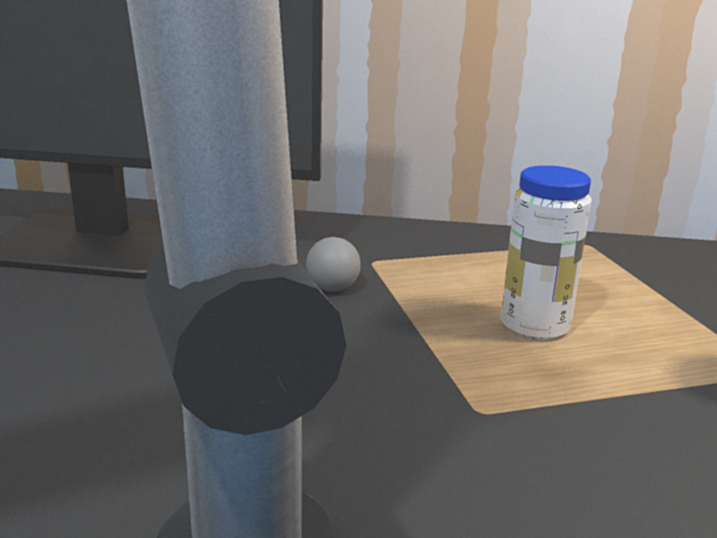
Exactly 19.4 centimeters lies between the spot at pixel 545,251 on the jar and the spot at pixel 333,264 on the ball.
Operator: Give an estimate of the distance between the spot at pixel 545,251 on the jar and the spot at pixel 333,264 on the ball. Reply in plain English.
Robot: The straight-line distance between the spot at pixel 545,251 on the jar and the spot at pixel 333,264 on the ball is 19.4 centimeters.
